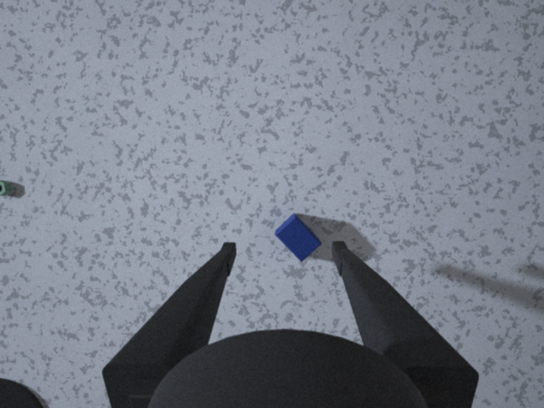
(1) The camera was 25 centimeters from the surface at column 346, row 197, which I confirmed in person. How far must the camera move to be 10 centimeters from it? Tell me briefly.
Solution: That would be 15 centimeters.
